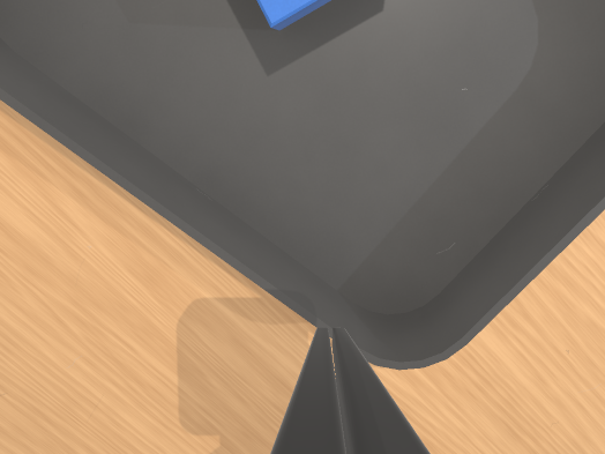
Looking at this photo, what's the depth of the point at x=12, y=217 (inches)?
10.1
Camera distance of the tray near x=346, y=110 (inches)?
9.3
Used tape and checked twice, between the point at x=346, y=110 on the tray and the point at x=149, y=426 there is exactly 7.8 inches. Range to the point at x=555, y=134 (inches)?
9.8
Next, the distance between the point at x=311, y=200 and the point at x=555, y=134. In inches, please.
4.3
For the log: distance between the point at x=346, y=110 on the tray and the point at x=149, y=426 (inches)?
7.8
